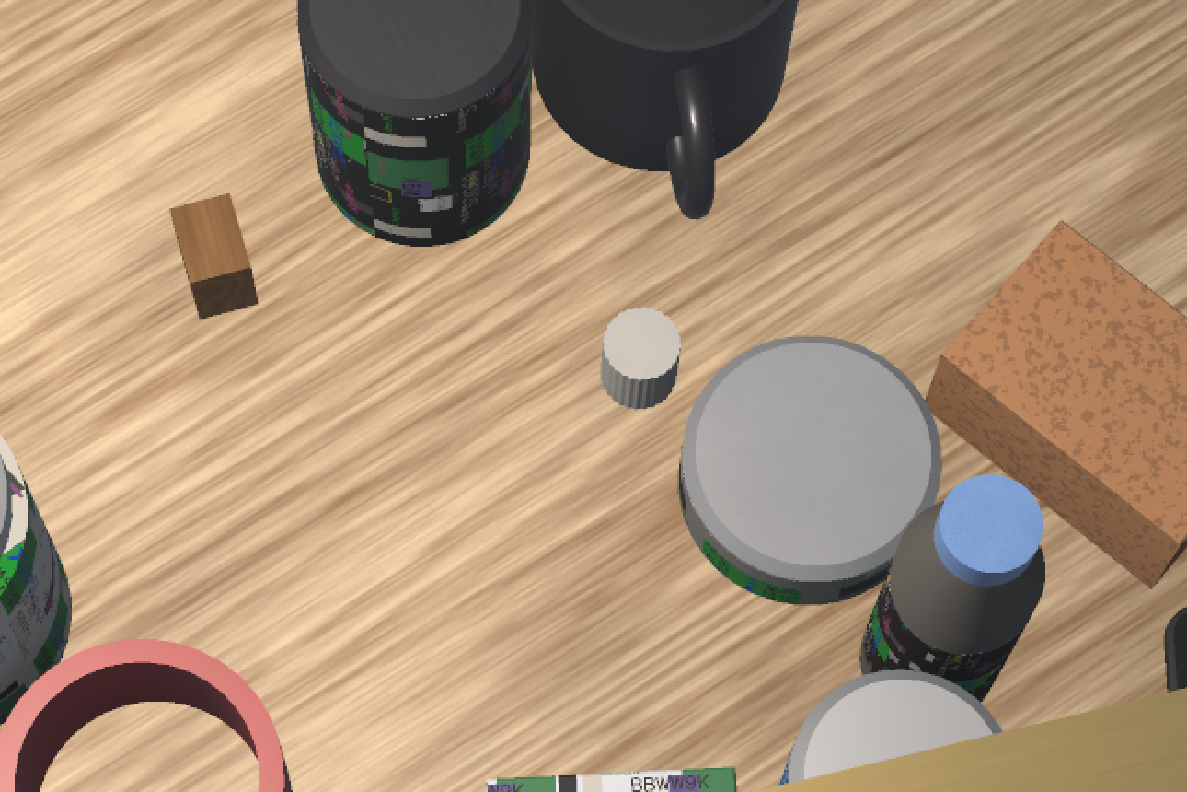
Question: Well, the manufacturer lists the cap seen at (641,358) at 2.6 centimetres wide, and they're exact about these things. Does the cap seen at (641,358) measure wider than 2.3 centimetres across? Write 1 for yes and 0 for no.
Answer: 1

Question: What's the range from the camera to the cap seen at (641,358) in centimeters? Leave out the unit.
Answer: 107.2

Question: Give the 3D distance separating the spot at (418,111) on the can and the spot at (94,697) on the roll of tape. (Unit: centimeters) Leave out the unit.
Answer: 21.8

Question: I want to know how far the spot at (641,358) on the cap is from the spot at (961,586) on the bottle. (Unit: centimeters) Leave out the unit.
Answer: 17.3

